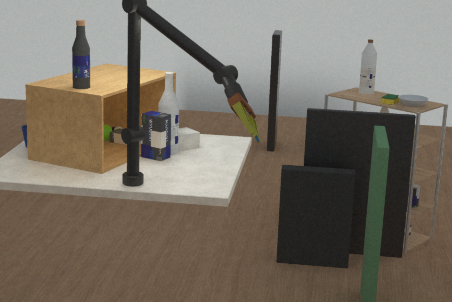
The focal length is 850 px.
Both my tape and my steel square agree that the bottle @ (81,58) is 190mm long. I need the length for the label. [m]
0.19
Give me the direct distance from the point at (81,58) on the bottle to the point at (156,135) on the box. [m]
0.32
